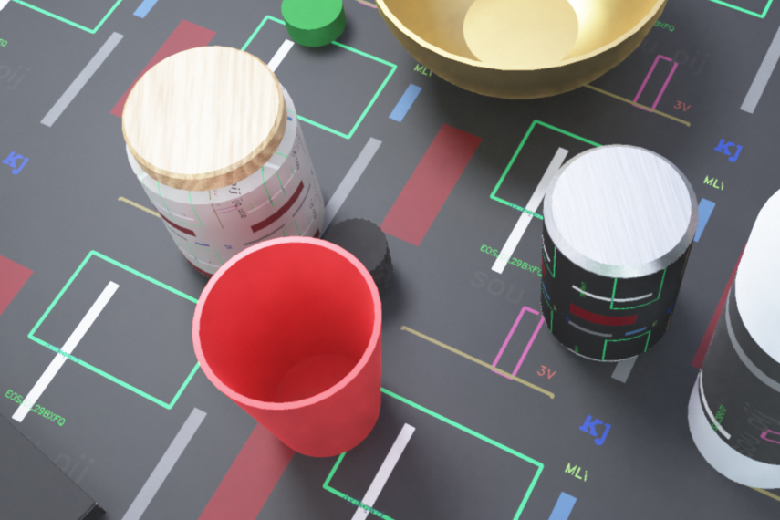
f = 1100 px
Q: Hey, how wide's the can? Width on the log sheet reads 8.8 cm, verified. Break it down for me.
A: True span ≈ 8.8 cm (given)
There's nothing to calculate: the width is 8.8 cm.
